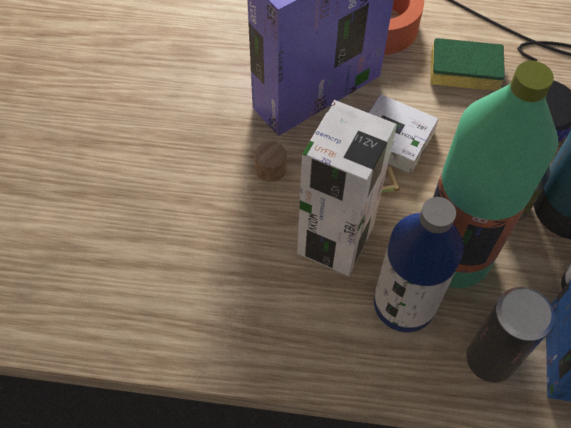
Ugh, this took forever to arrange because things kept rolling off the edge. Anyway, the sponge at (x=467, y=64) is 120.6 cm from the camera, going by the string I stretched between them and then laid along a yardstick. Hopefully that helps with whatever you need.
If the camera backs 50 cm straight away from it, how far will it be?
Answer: 170.6 cm
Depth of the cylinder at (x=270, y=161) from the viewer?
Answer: about 109.7 cm
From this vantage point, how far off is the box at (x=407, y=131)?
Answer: about 113.6 cm
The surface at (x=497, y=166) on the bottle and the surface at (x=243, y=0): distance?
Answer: about 70.3 cm
